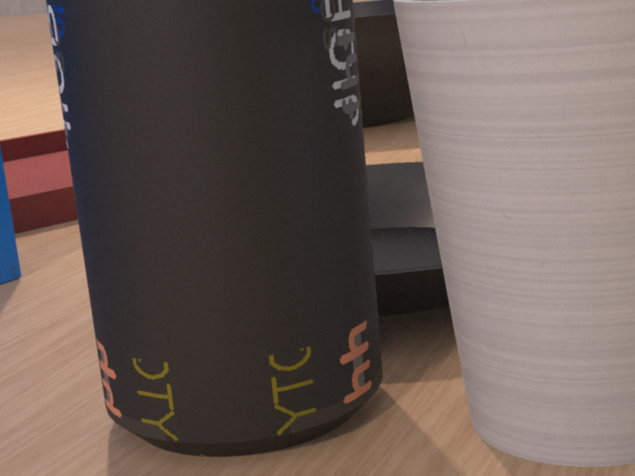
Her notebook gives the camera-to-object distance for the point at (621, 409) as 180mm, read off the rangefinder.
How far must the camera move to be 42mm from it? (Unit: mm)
Going by the figure you gave, it's 138mm.
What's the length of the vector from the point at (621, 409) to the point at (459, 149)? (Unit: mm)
It comes to 50mm.
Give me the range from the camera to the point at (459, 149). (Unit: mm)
The camera is 176mm from the point at (459, 149).
